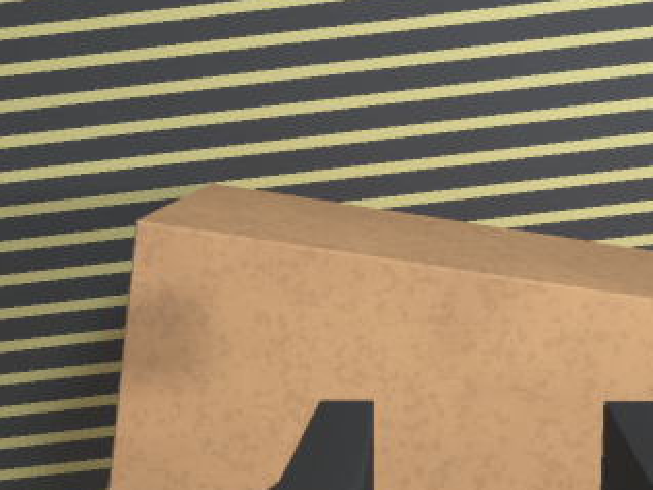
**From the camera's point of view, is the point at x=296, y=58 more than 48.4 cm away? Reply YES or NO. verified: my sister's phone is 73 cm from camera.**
NO

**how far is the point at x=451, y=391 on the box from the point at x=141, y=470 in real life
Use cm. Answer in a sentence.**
From the point at x=451, y=391 on the box to the point at x=141, y=470 it is 10.4 cm.

